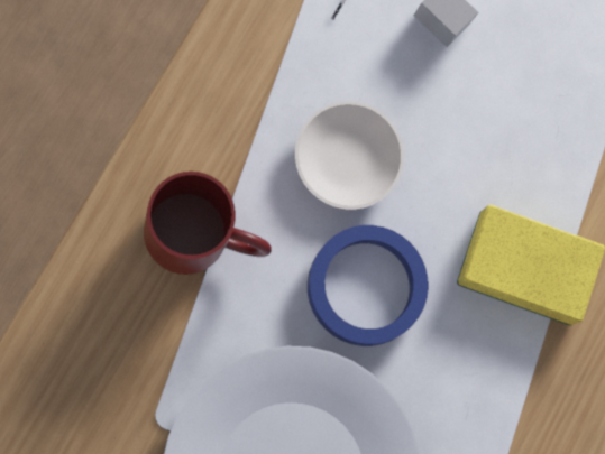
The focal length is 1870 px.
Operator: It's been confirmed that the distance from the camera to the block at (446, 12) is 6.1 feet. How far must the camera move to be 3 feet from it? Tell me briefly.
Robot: That comes to 3.1 feet.
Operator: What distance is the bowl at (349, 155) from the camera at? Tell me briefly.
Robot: The depth is 6.1 feet.
